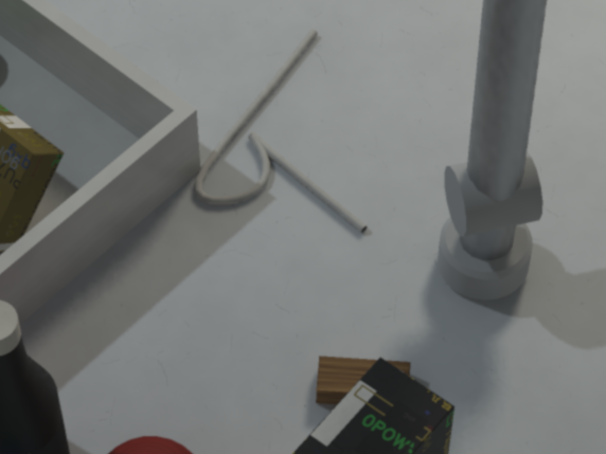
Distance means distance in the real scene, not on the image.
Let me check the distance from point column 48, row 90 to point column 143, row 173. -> 0.16 meters.
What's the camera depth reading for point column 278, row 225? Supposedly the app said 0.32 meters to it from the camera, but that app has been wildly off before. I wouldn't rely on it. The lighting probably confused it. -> 1.51 meters.
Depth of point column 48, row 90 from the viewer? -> 1.58 meters.
